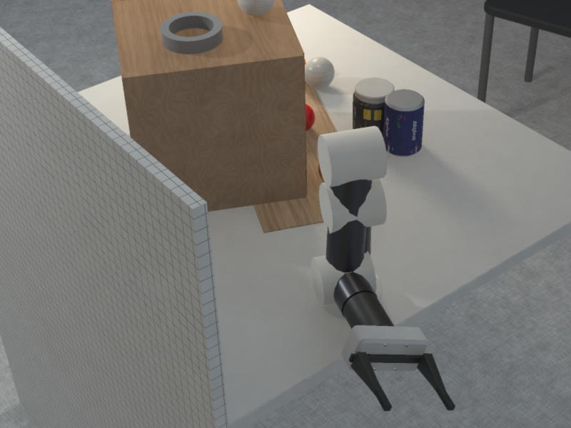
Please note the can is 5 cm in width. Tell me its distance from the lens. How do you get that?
Physical span = 5.0 cm (as stated)
Edge pixels: (384, 122), (422, 123)
Span in the image = sqrt((422 - 384)**2 + (123 - 122)**2) = 38 px
Focal length ~ 1020 px
Depth = focal length * physical span / span in the image = 1020 * 5.0 / 38 = 134.2 cm
